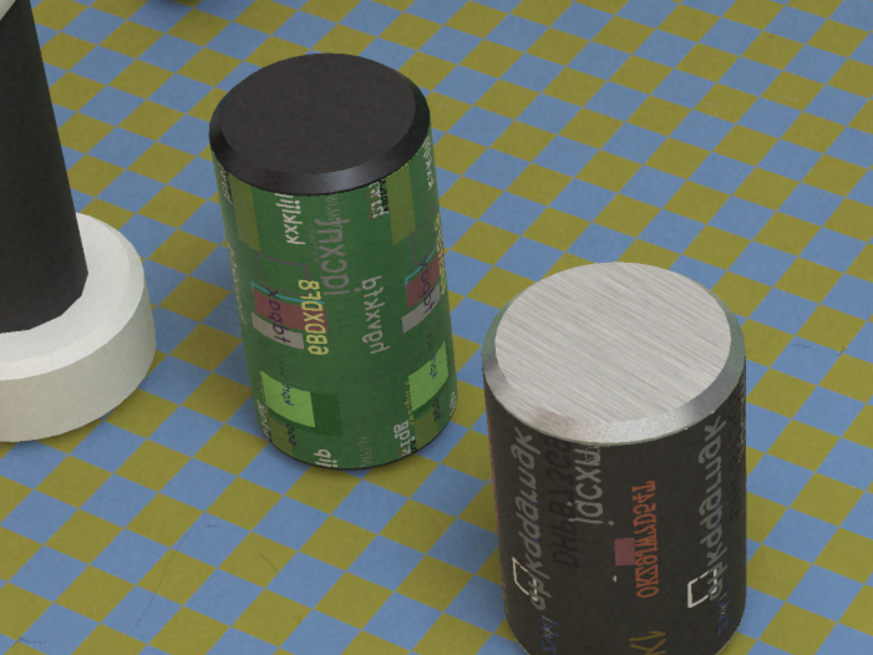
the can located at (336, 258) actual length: 132 mm
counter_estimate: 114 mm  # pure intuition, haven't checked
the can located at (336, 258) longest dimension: 132 mm
